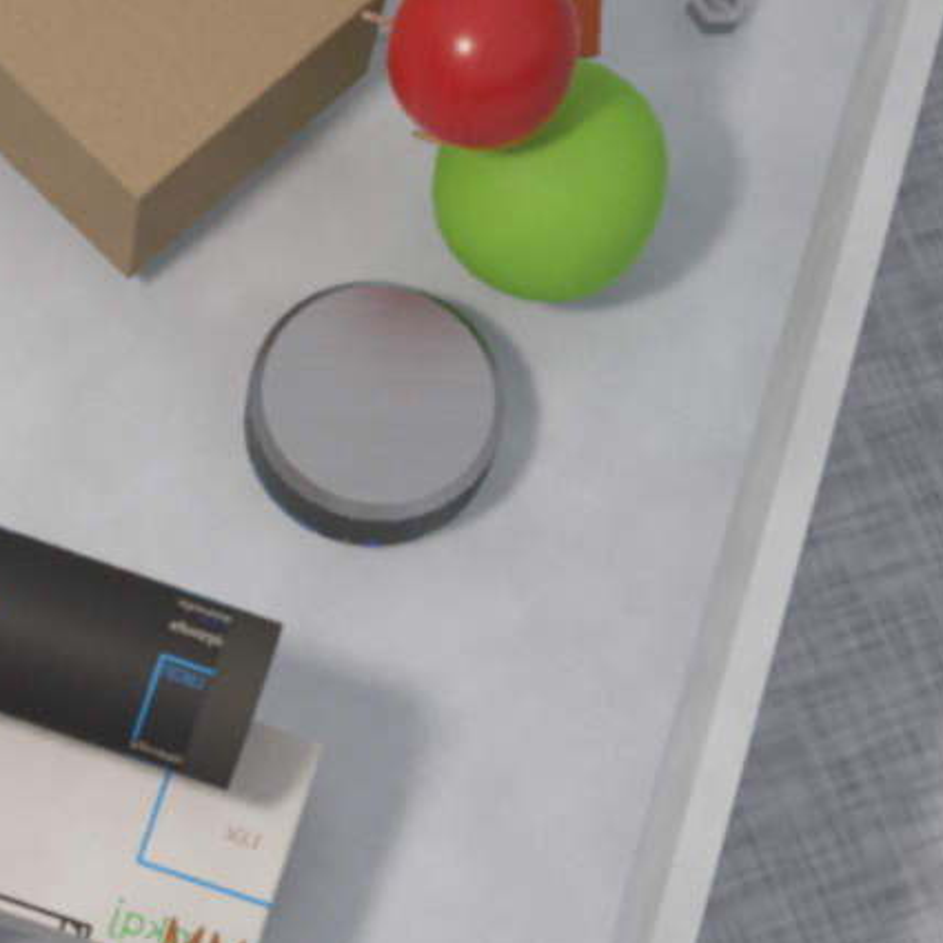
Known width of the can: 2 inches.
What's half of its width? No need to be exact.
1 inch
